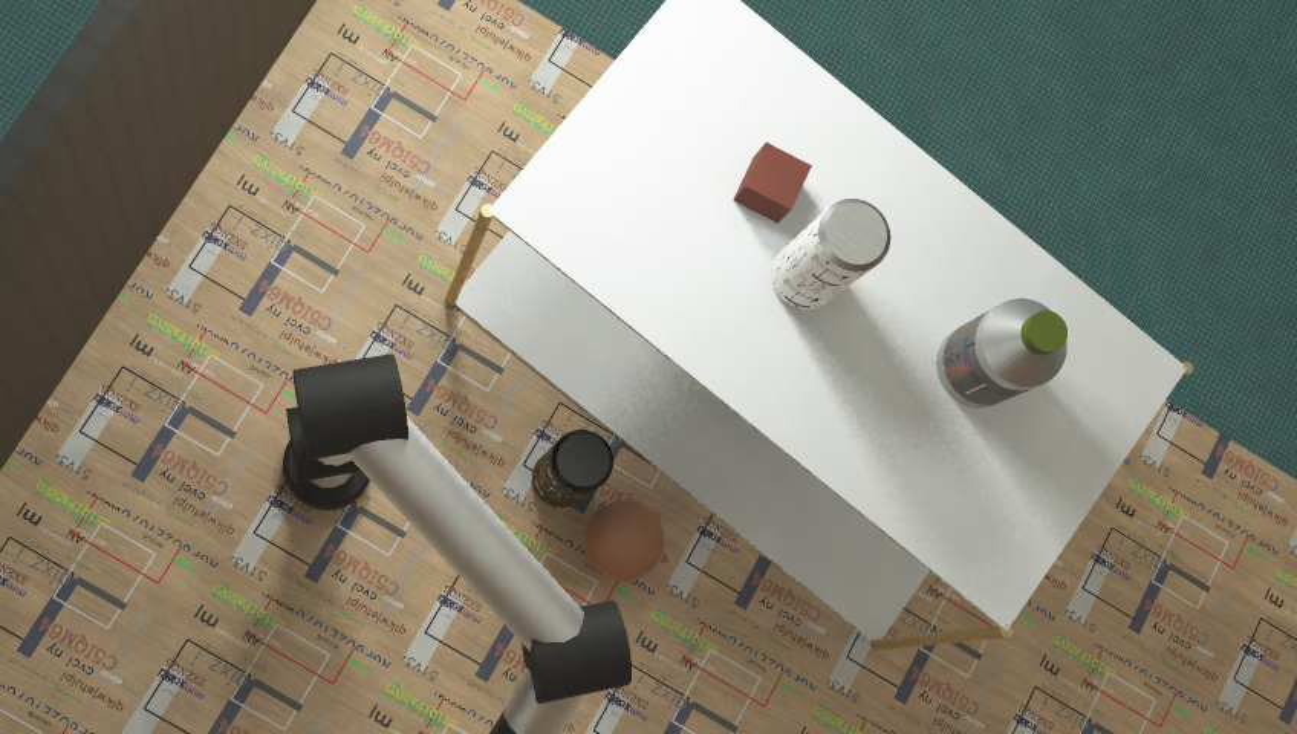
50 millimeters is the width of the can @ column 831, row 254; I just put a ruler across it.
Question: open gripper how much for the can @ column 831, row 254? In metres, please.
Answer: The answer is 0.05 m.

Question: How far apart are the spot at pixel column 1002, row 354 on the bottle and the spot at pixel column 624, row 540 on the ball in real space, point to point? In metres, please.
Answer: I get 0.42 m.

